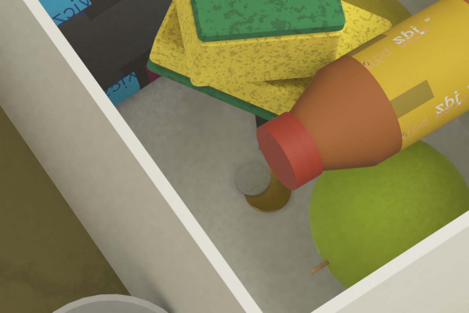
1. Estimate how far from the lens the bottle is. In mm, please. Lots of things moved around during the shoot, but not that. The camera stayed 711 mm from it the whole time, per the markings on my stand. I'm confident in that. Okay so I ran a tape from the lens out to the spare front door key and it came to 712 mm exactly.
That's given as 711 mm.
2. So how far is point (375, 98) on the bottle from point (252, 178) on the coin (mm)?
I get 204 mm.
